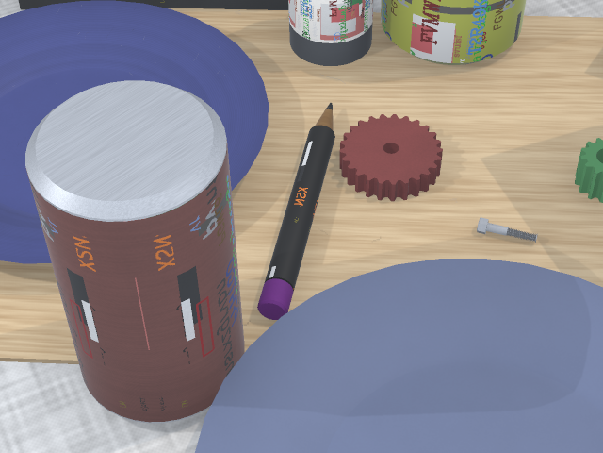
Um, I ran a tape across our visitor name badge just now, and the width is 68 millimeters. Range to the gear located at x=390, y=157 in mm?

515 millimeters.

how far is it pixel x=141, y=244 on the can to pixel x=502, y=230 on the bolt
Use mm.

197 millimeters.

